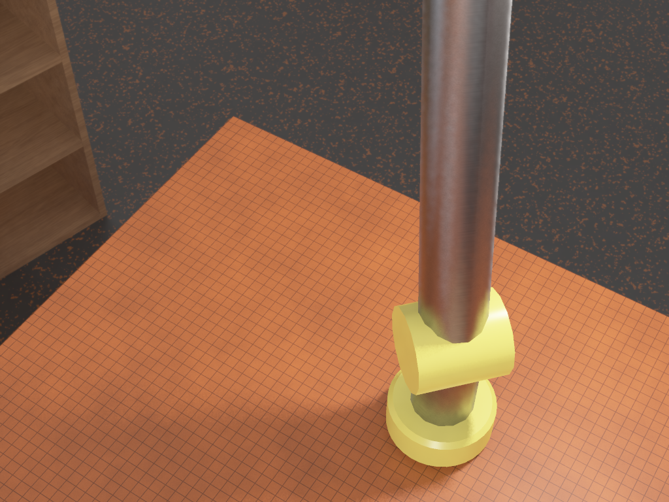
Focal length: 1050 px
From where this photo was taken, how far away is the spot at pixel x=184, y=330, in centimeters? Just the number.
90
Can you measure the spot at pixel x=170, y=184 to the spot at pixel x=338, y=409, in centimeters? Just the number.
29
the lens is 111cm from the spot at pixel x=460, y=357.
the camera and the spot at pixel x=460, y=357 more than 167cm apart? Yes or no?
No.
